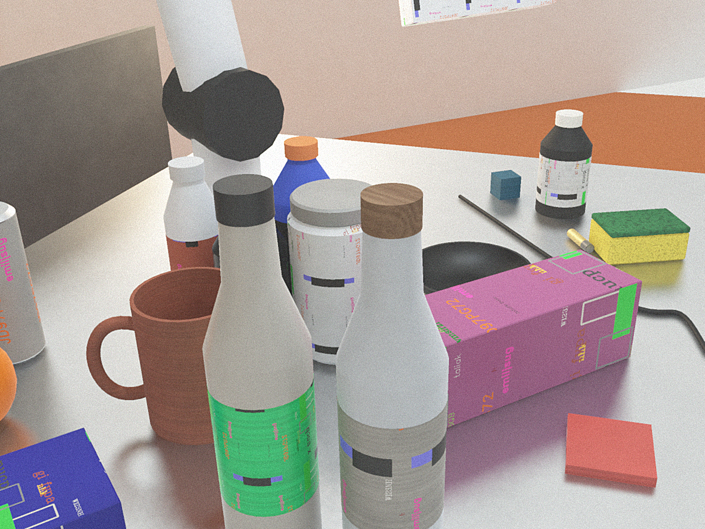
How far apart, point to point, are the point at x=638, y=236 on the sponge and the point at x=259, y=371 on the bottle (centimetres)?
53 cm
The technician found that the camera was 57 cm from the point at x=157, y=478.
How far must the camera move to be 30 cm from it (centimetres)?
That would be 27 cm.
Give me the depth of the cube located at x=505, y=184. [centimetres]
That's 103 cm.
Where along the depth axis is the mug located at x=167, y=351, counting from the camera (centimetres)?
That's 57 cm.
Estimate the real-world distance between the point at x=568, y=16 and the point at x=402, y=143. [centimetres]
Straight line: 143 cm.
